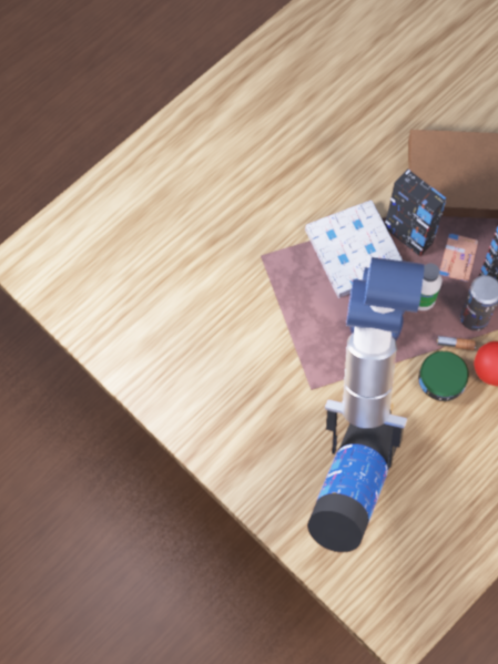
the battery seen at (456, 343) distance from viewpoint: 2.39 meters
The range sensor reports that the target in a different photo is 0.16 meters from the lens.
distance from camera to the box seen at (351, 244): 2.45 meters
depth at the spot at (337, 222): 2.47 meters
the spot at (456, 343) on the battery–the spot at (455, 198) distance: 0.28 meters
